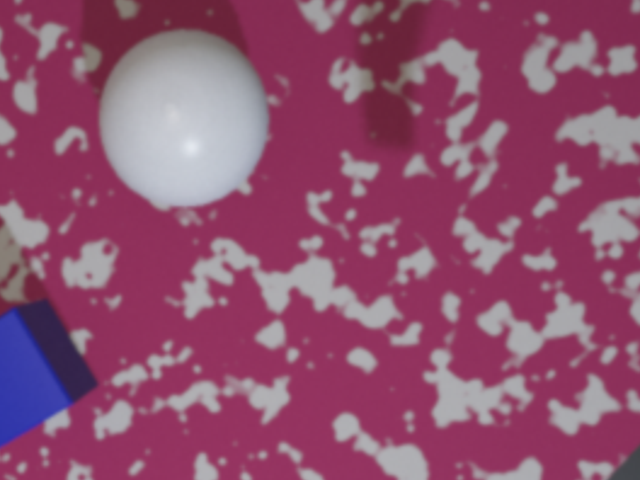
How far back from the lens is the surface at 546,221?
24.2 cm

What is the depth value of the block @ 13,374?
21 cm

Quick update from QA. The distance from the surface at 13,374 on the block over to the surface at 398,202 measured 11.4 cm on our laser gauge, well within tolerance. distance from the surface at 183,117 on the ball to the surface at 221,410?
8.9 cm

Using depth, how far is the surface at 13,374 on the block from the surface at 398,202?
11.4 cm

